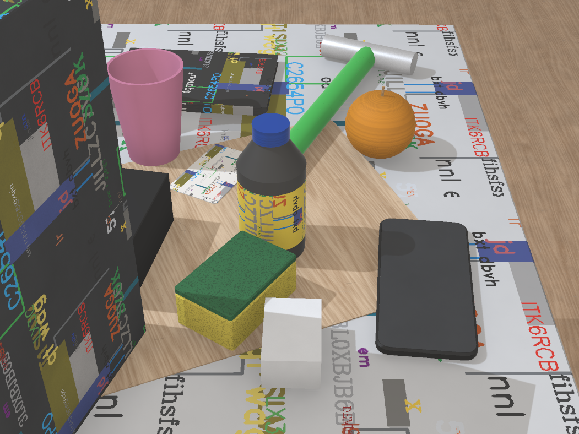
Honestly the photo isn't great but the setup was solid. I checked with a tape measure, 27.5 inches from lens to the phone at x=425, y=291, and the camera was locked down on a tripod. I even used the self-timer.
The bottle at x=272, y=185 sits 26.9 inches from the camera.
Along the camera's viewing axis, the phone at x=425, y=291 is 27.5 inches out.
